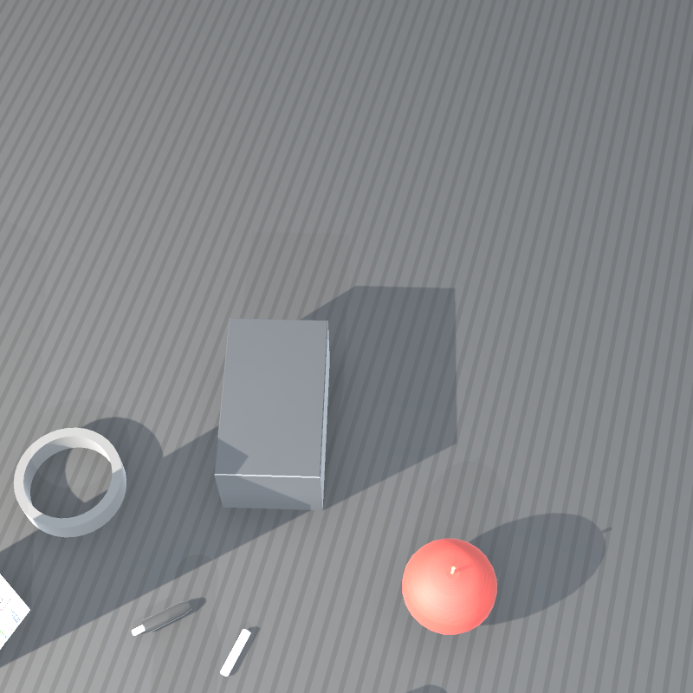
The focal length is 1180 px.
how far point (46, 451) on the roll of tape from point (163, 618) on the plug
0.187 m

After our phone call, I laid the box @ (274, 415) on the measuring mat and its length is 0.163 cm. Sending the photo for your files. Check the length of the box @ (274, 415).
I think there's been a mix-up: it looks like 0.163 m, not 0.163 cm.

